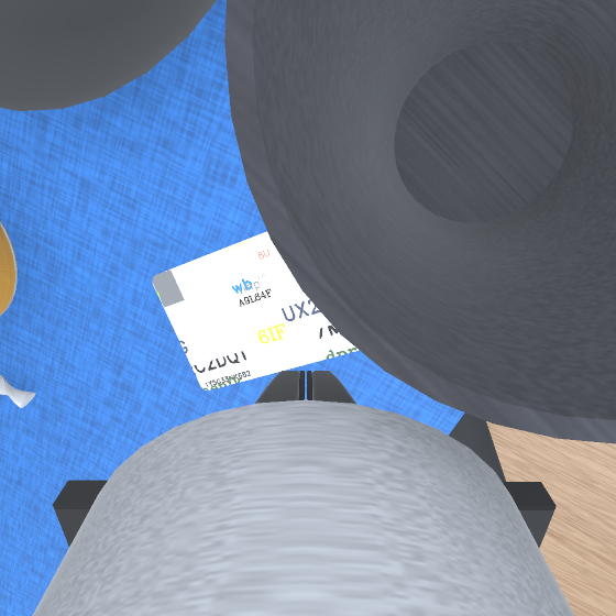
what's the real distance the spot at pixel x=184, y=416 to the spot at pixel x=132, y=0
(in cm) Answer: 15.7 cm or so.
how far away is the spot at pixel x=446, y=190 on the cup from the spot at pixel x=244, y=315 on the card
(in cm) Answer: They're about 8.6 cm apart.
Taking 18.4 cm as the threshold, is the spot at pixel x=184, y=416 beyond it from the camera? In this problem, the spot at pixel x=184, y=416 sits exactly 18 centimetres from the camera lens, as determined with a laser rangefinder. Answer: Nope
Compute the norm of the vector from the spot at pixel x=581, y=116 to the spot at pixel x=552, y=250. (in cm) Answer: I get 4.7 cm.
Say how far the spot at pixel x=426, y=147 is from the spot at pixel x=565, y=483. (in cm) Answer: I get 90.9 cm.
